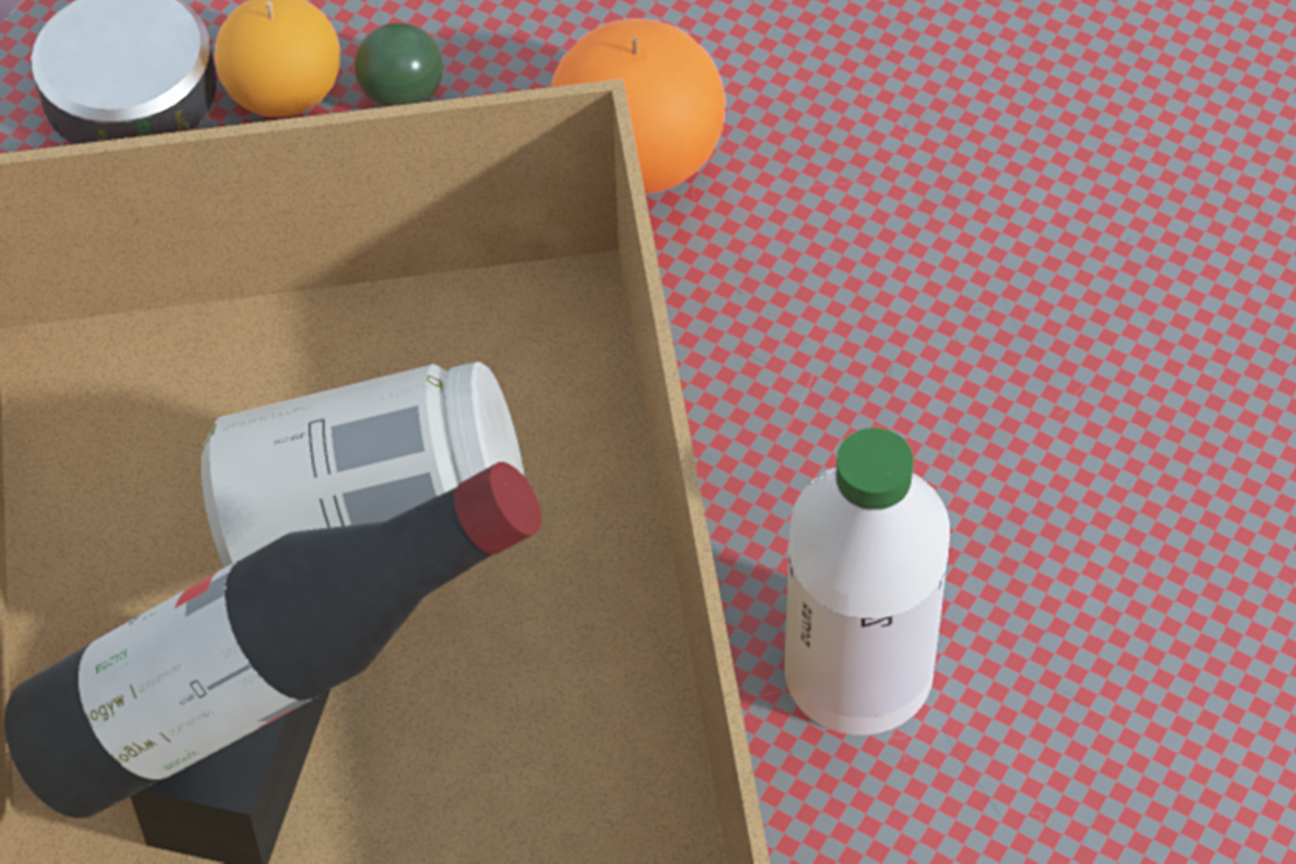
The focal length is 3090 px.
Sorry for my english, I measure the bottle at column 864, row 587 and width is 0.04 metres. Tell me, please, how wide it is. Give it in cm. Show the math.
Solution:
Real size = 4.0 cm (your figure)
No estimate is needed, so the answer is 4.0 cm.
